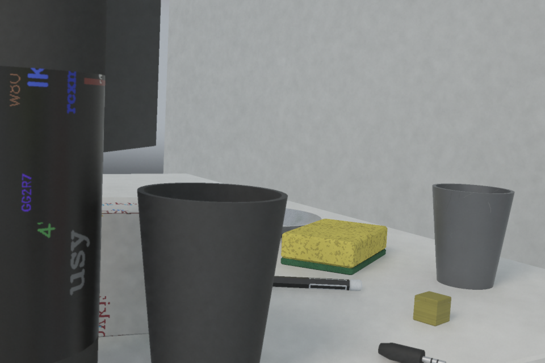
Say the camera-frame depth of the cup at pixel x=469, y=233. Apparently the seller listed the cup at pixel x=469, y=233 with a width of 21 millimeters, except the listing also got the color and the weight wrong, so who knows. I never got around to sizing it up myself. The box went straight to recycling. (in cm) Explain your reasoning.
Actual span ≈ 5.6 cm
Edge pixels: (434, 233), (503, 239)
Apparent span = √((503 - 434)² + (239 - 233)²) = 69 px
Focal length ≈ 680 px
Depth = focal length × actual span / apparent span = 680 × 5.6 / 69 = 55.2 cm
